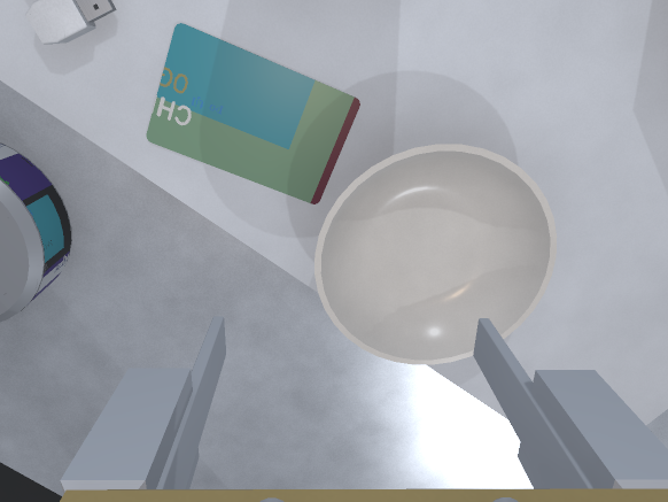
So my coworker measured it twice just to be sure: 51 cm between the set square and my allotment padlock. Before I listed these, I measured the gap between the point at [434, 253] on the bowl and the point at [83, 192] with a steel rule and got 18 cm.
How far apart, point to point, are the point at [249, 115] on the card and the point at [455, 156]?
9.6 cm
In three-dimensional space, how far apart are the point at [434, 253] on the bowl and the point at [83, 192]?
It comes to 18 cm.
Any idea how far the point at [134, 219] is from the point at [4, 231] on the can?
Straight line: 5.6 cm.
